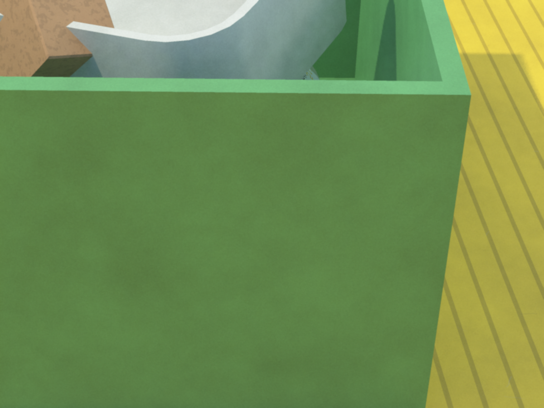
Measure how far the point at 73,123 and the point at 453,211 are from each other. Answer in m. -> 0.15 m.
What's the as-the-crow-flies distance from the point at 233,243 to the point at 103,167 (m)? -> 0.06 m.
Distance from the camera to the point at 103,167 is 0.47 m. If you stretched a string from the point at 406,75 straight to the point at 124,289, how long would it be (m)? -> 0.16 m.
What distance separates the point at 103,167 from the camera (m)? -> 0.47 m.
